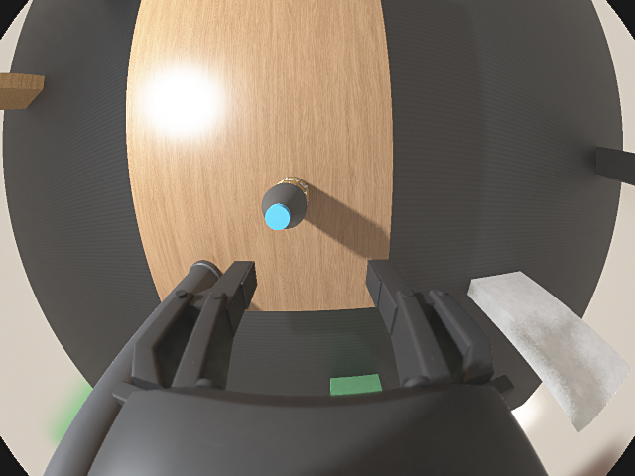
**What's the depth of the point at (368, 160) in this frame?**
0.449m

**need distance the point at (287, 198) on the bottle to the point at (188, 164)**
0.304m

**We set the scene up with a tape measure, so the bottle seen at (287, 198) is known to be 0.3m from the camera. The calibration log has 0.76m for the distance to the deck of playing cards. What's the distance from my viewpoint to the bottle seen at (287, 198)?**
0.3m

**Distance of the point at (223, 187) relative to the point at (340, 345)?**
1.518m

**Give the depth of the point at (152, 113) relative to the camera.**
0.391m

